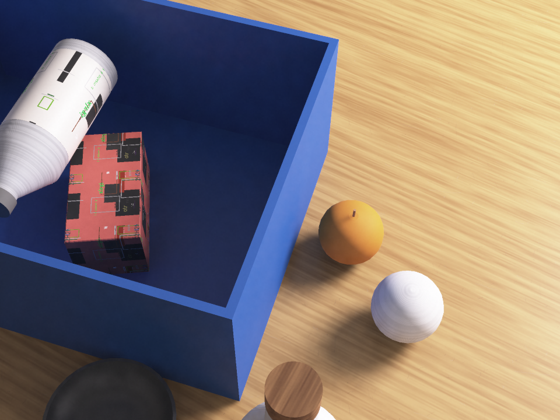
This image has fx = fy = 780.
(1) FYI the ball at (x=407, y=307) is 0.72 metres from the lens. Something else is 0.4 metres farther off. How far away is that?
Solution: 1.12 metres.
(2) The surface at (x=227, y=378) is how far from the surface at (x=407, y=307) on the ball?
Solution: 0.178 metres.
